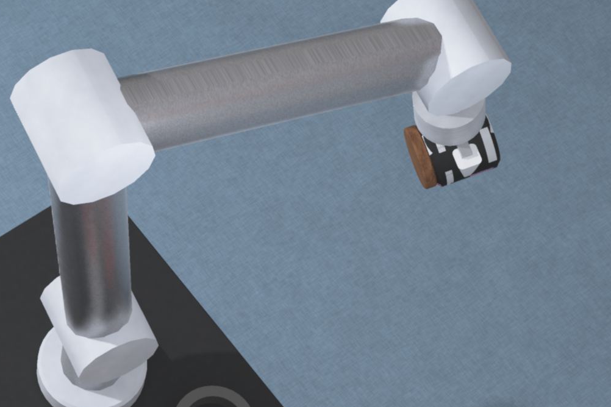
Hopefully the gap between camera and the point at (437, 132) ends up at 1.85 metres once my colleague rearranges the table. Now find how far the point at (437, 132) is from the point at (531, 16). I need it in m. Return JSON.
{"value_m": 1.39}

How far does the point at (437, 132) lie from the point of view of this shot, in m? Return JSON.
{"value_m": 2.4}

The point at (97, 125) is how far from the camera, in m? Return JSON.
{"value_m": 1.97}

